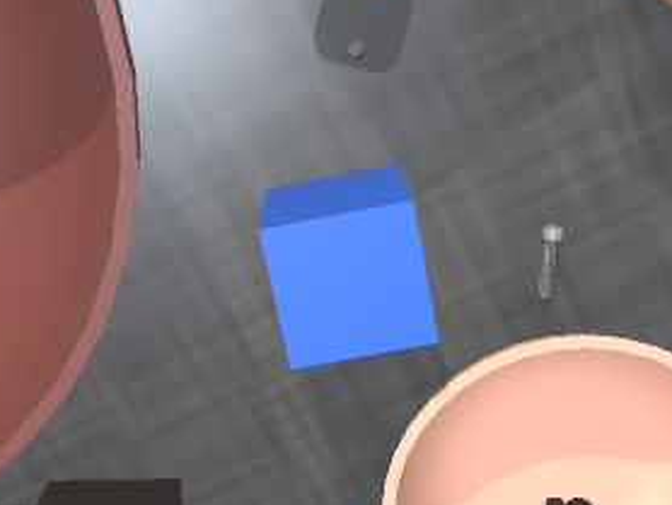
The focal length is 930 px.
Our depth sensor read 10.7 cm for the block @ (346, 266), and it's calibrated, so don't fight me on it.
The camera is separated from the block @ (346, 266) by 10.7 cm.
